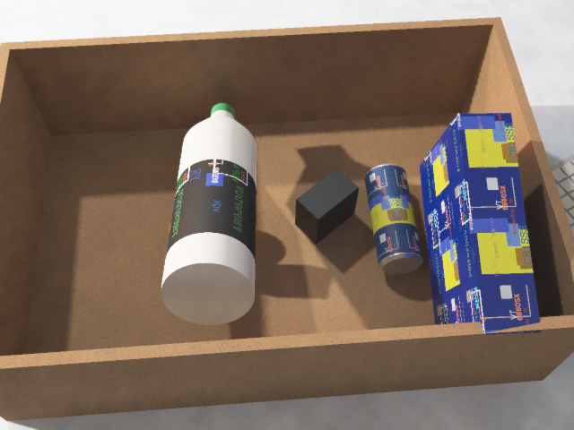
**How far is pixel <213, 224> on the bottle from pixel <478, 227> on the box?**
253 mm or so.

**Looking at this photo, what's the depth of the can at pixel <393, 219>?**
It's roughly 822 mm from the lens.

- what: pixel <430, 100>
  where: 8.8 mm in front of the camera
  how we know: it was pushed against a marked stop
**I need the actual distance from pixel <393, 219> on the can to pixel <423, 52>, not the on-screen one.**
Around 219 mm, point to point.

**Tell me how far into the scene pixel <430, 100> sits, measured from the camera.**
8.8 mm can't be right. It looks like about 946 mm.

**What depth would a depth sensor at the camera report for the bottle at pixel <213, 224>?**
658 mm or so.

